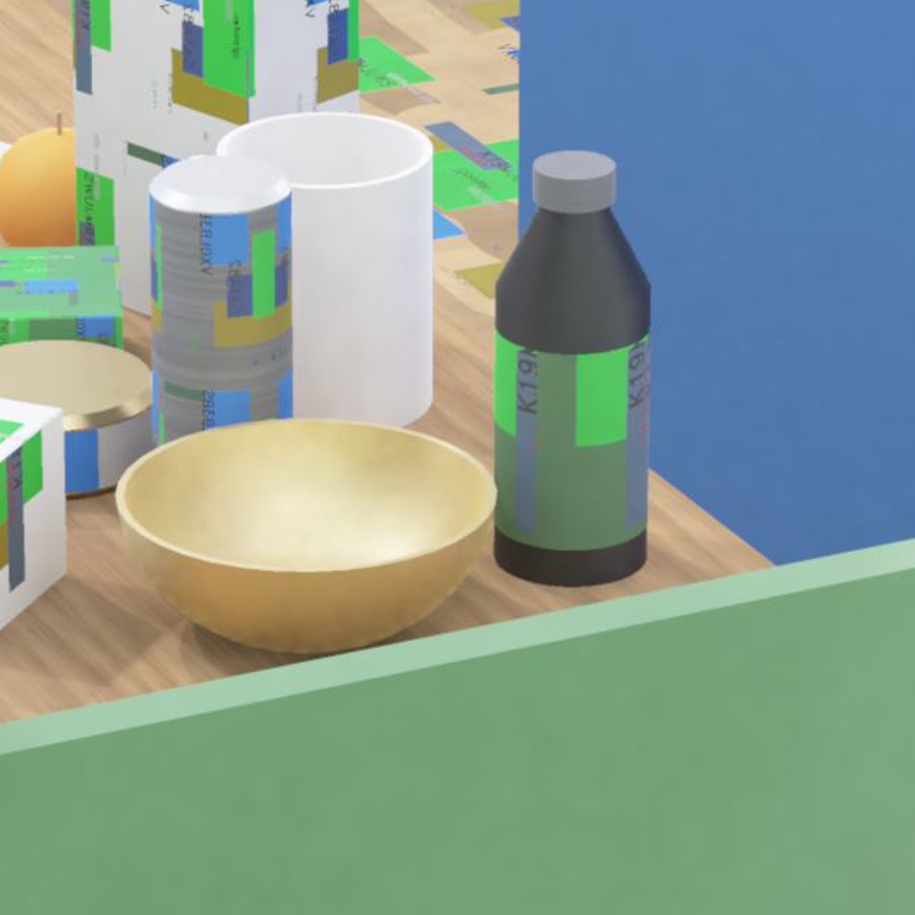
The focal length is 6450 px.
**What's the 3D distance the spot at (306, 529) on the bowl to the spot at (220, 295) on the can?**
0.3 ft

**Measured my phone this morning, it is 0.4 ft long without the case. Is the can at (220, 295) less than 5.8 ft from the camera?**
no

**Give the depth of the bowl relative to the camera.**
7.9 ft

